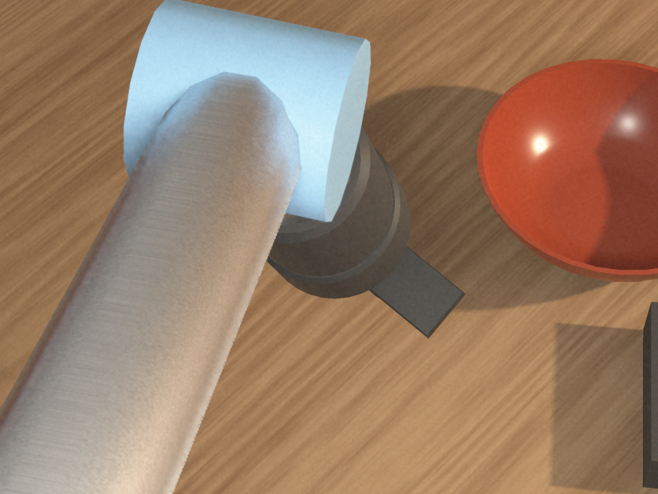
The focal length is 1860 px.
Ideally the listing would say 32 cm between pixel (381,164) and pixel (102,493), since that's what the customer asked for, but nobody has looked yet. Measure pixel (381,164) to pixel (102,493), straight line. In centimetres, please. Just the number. 31.4
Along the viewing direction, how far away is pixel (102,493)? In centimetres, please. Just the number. 40.3
